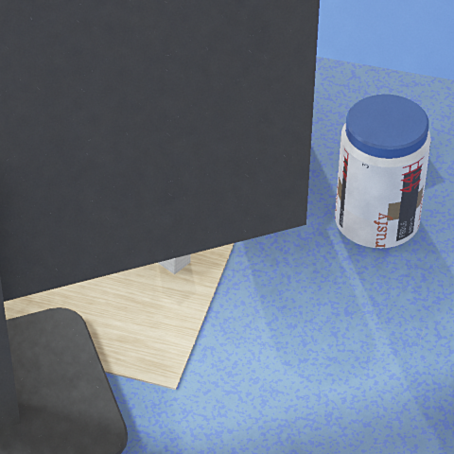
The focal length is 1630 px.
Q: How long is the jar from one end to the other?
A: 0.14 meters
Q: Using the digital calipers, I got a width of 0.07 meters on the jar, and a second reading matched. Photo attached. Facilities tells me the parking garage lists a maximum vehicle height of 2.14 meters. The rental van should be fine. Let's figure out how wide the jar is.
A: 0.07 meters
